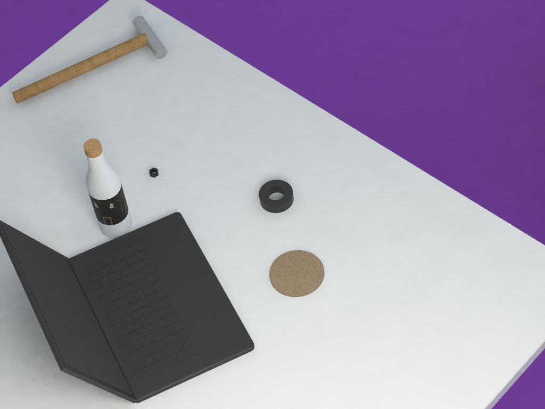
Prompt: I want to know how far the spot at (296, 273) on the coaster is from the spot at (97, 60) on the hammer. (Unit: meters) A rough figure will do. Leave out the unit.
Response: 0.7

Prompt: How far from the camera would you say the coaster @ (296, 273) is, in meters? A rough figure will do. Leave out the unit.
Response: 2.5

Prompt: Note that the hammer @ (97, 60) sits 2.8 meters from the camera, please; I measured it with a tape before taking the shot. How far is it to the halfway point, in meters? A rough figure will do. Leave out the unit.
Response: 1.4

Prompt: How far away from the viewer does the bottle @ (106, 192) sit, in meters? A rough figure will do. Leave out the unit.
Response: 2.5

